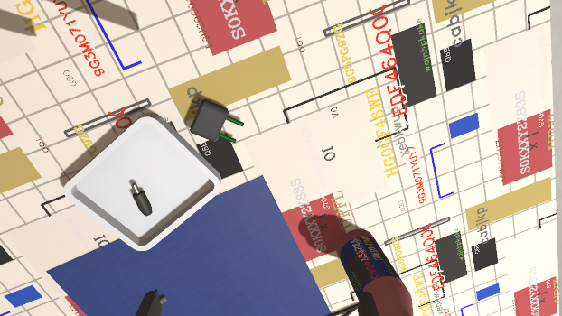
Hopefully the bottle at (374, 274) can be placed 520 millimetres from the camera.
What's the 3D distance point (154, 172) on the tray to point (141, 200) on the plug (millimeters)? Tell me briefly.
Around 31 millimetres, point to point.
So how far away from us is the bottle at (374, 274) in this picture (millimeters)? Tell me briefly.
About 365 millimetres.
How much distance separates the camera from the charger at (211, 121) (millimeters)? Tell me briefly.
Estimated at 343 millimetres.
